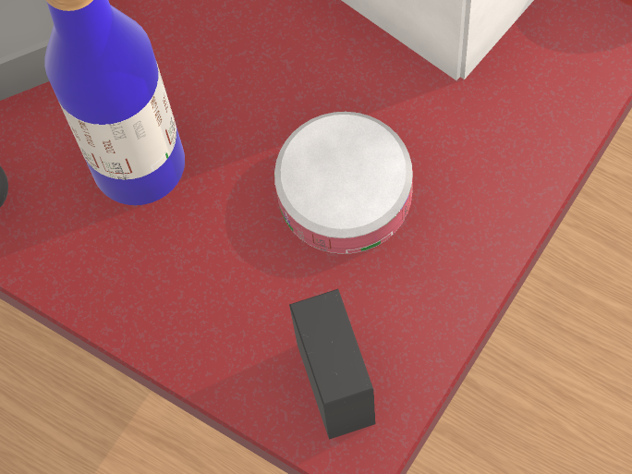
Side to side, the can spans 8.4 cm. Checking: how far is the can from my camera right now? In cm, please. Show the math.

Actual size ≈ 8.4 cm, as given
Edge pixels: (275, 182), (412, 182)
Apparent size = 412 − 275 = 137 px
Focal length ≈ 1520 px
Distance from the camera = focal length × actual size / apparent size = 1520 × 8.4 / 137 = 93.2 cm
